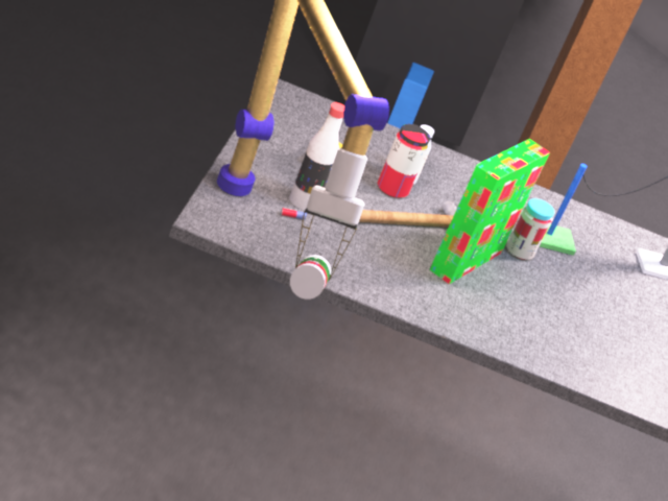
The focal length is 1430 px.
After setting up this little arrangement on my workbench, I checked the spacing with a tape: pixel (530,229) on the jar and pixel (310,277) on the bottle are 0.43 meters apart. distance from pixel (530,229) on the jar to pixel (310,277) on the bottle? 0.43 meters
